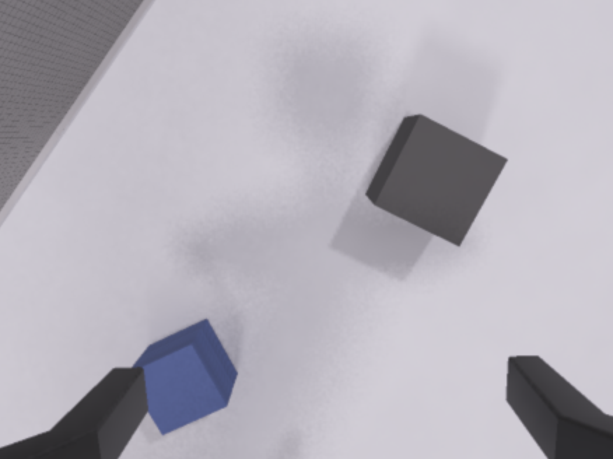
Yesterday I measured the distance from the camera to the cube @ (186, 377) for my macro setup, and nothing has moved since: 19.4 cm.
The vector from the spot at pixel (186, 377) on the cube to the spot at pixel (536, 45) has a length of 18.3 cm.
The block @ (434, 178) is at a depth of 17.4 cm.
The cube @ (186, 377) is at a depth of 19.4 cm.
